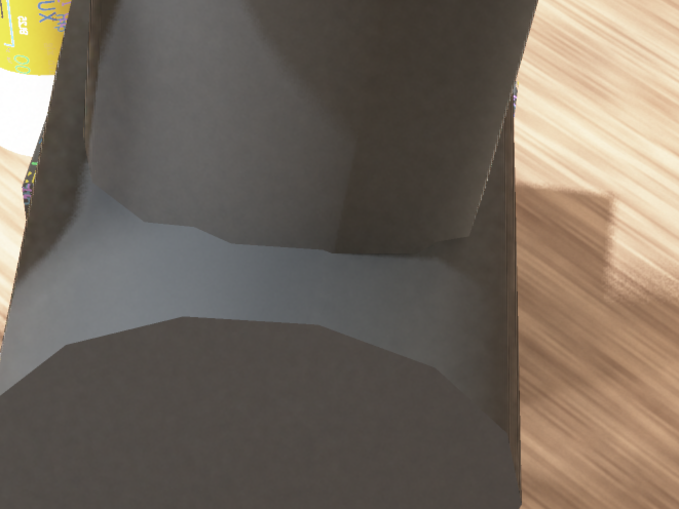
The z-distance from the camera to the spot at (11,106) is 0.67 m.
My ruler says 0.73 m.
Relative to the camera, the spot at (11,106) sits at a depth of 0.73 m.
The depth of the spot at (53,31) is 0.699 m.
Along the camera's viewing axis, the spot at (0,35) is 0.703 m out.
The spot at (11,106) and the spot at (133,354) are 0.364 m apart.
